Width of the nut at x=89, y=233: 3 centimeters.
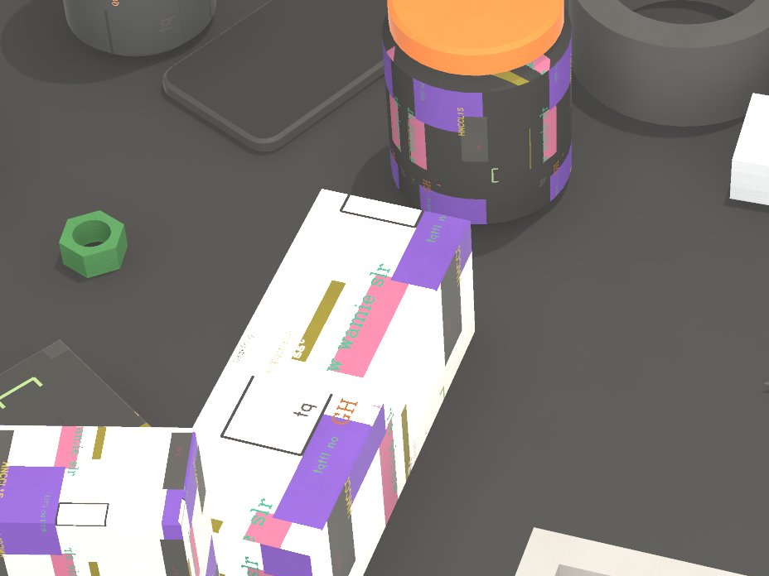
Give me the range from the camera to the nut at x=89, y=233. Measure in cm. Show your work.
Actual size = 3.0 cm (your figure)
Edges: (61, 253), (125, 235)
Size in the image = √((125 − 61)² + (253 − 235)²) = 66 px
Focal length ≈ 2630 px
Depth = focal length × actual size ÷ size in the image = 2630 × 3.0 ÷ 66 = 119.5 cm
